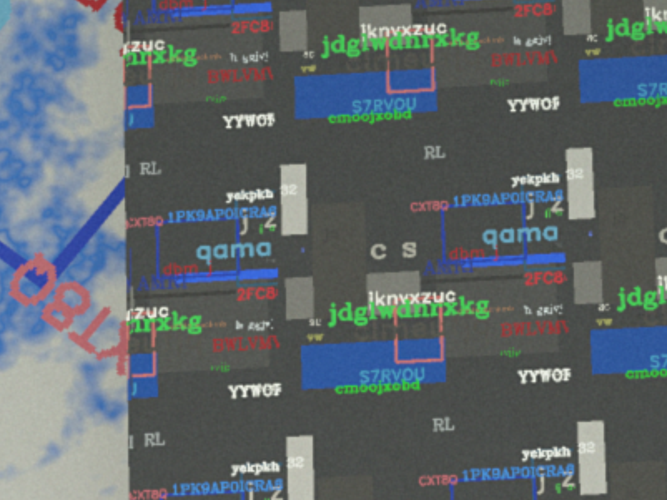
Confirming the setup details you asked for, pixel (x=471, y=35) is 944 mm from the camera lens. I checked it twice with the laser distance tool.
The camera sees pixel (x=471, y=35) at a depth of 944 mm.
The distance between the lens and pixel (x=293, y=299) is 932 mm.
